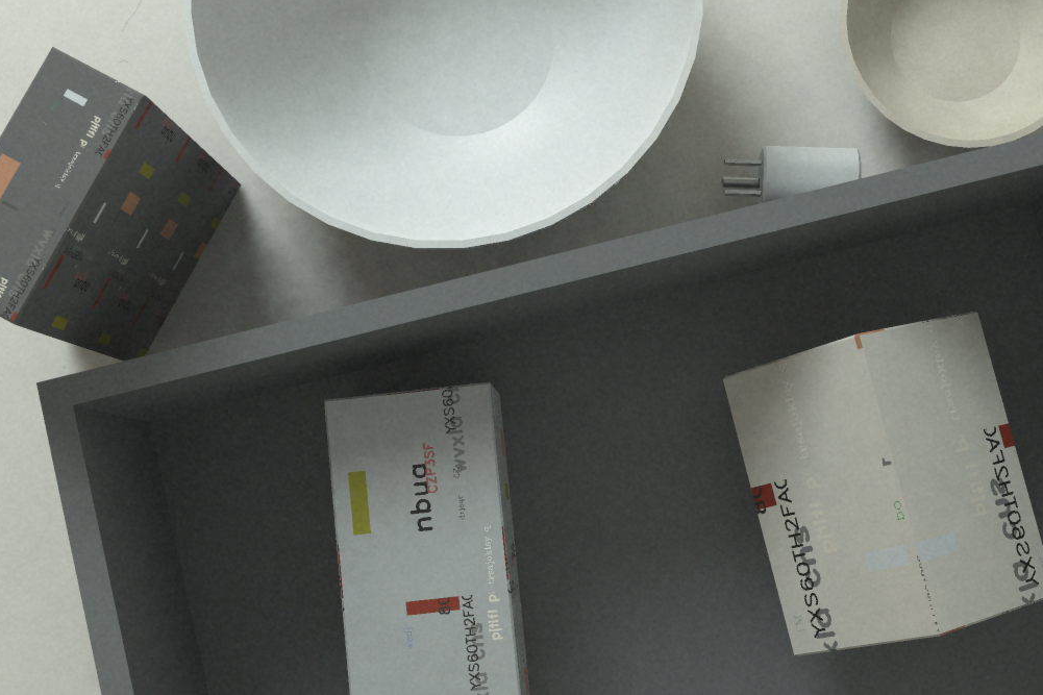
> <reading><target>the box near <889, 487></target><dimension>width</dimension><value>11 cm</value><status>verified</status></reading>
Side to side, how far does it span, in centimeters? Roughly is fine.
11 cm
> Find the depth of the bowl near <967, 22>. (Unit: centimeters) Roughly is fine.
89 cm
